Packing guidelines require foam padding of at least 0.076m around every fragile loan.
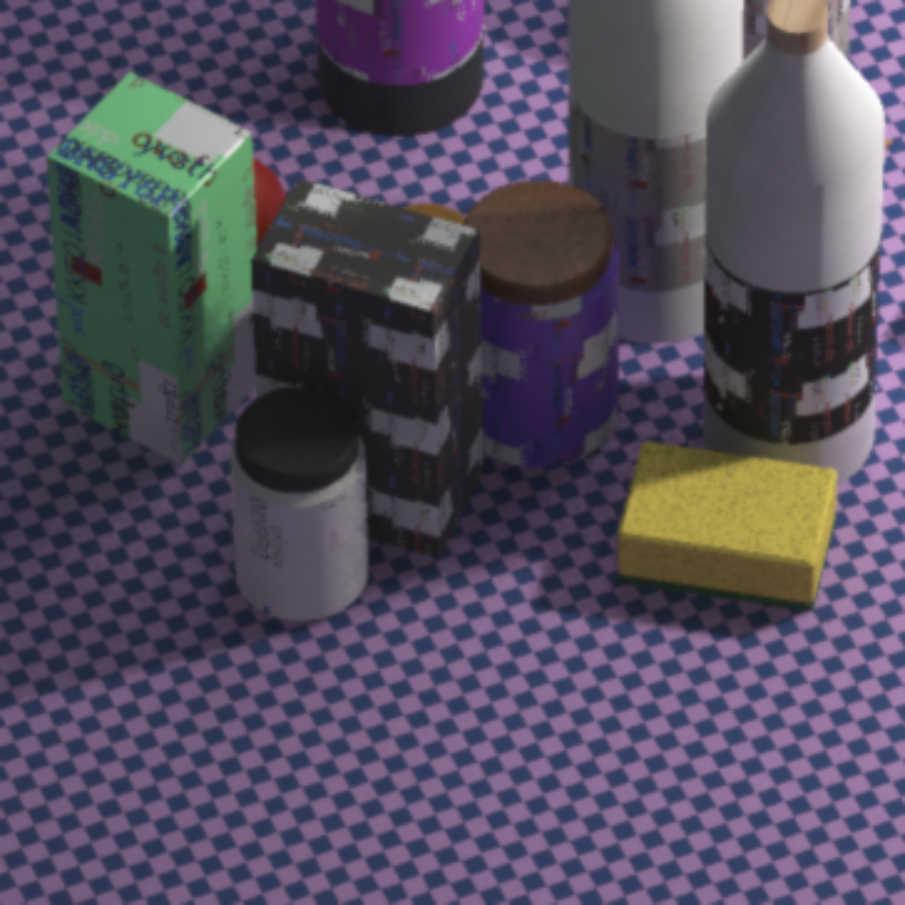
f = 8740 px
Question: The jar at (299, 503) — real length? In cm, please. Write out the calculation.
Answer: Depth: about 434.9 cm
Edge pixels: (295, 386), (303, 619)
Size in the image = sqrt((303 - 295)^2 + (619 - 386)^2) = 233 px
Actual size = depth * size in the image / focal length = 434.9 * 233 / 8740 = 11.6 cm
